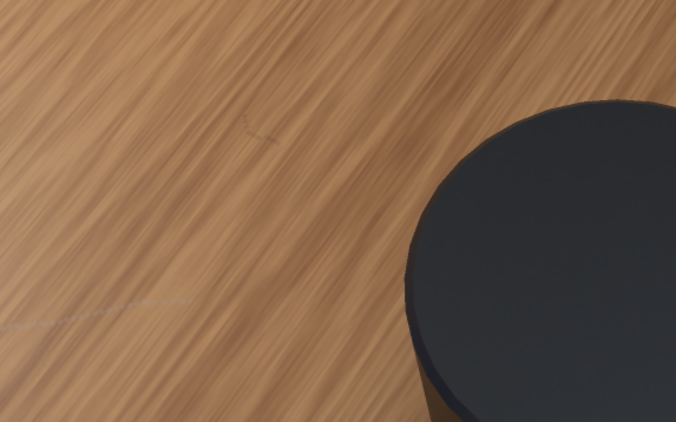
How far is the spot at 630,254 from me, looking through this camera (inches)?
about 7.2 inches

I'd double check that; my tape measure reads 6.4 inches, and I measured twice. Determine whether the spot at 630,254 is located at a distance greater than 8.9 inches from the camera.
no

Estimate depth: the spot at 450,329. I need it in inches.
about 6.3 inches

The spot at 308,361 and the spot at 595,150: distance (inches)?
about 1.8 inches

